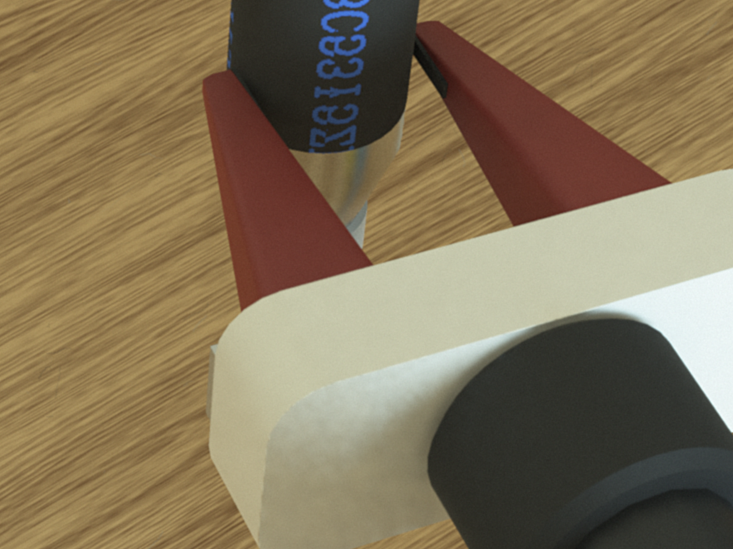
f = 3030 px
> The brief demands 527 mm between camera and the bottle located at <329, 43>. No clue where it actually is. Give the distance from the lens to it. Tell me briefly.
Looks like 667 mm.
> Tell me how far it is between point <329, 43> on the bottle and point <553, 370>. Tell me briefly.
108 mm
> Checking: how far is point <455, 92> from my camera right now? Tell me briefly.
It's about 688 mm away.
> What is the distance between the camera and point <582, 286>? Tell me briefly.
Roughly 614 mm.
